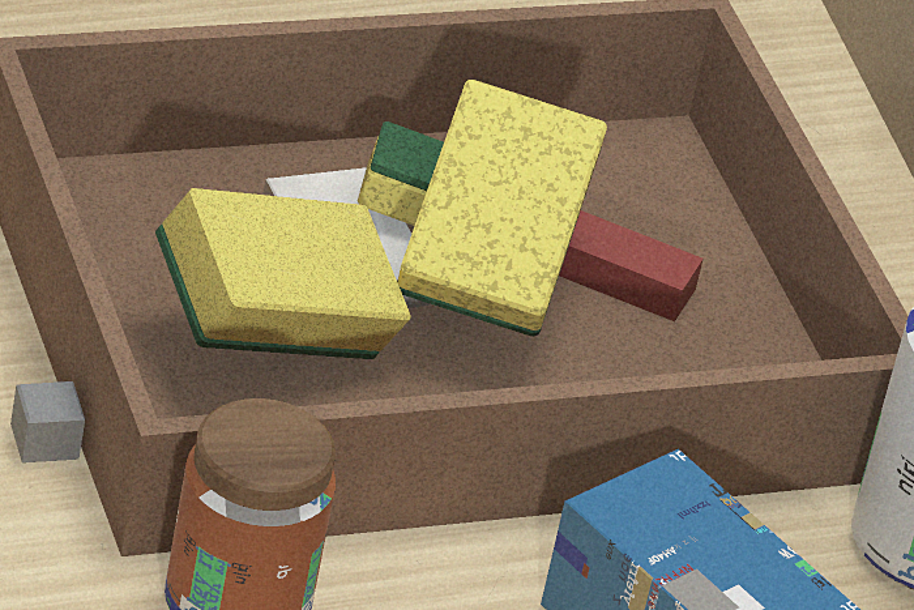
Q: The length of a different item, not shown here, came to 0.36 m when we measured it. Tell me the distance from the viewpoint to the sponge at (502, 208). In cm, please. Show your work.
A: Real span ≈ 11.6 cm
Opposite edges: (465, 314), (536, 101)
Apparent span = √((536 - 465)² + (314 - 101)²) = 225 px
Focal length ≈ 4840 px
Depth = focal length × real span / apparent span = 4840 × 11.6 / 225 = 249.5 cm
